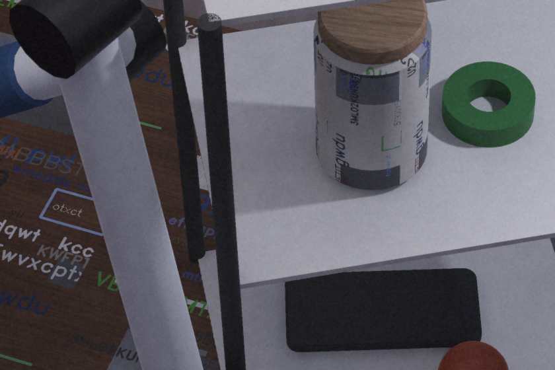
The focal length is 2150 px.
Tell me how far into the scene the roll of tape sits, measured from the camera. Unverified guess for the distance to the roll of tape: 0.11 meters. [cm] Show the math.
Real span ≈ 6.7 cm
Endpoints: (442, 104), (534, 104)
Span in the image = 534 - 442 = 92 px
Distance from the camera = focal length · real span / span in the image = 2150 · 6.7 / 92 = 156.6 cm
